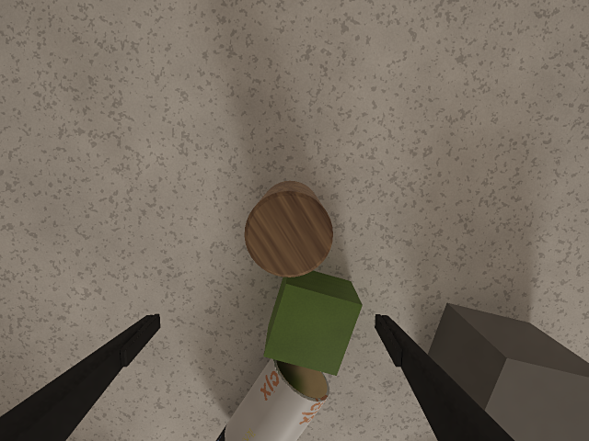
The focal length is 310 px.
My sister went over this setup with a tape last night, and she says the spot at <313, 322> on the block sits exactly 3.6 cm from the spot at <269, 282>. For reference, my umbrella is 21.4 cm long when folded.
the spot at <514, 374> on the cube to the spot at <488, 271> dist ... 5.6 cm
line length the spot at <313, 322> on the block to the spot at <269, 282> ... 3.6 cm
